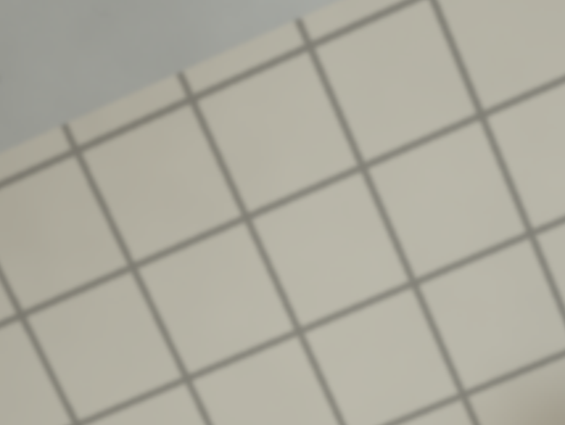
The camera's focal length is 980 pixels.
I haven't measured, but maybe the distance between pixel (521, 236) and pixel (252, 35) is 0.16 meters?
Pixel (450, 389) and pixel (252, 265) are 0.063 meters apart.
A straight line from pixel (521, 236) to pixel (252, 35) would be 0.087 meters long.
